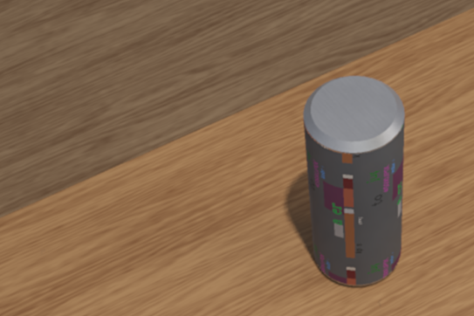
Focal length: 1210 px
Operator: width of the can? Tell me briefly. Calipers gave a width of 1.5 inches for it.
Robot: 1.5 inches
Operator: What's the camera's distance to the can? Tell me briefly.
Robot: Depth: 18.6 inches.
